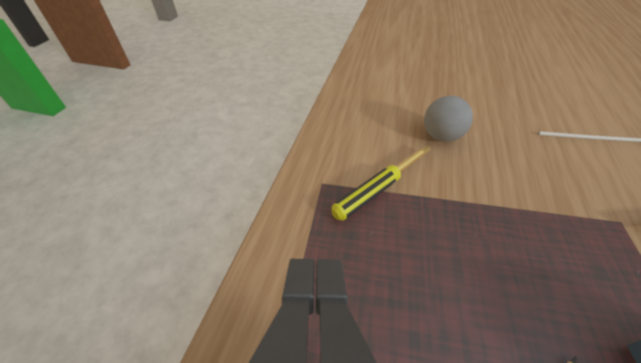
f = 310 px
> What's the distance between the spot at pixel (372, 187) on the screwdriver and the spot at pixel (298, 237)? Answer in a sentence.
My estimate is 7 cm.
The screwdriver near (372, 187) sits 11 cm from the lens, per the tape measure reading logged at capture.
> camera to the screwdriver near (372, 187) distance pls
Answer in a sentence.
That's 11 cm.
